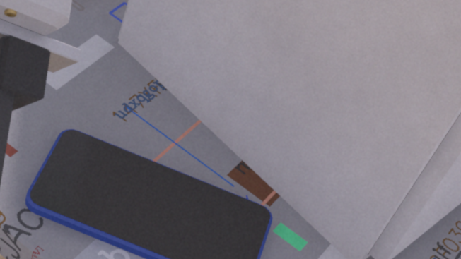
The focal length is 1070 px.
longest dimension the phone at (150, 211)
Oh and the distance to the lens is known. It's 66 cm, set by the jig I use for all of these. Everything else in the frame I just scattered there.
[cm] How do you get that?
Distance from the camera = 66.0 cm (given)
Opposite edges: (41, 165), (261, 255)
Apparent size = sqrt((261 - 41)^2 + (255 - 165)^2) = 238 px
True size = distance from the camera * apparent size / focal length = 66.0 * 238 / 1070 = 14.7 cm
